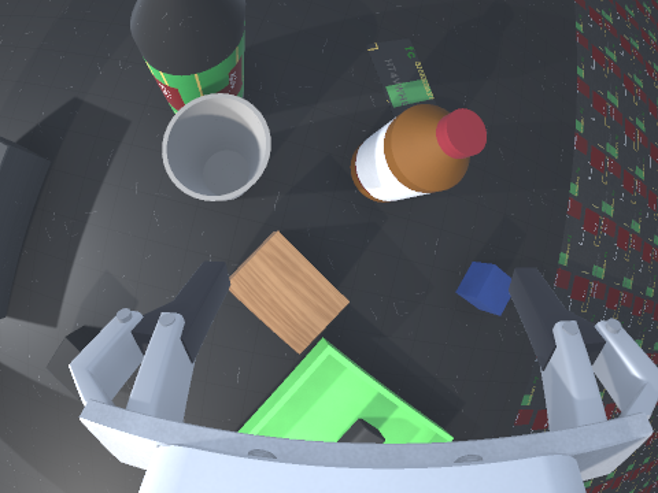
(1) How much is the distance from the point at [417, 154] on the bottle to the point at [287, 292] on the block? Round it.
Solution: About 0.14 m, straight-line.
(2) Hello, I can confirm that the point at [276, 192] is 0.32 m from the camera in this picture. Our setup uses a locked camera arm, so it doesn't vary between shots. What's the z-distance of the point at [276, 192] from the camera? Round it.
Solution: According to the information above, 0.32 m.
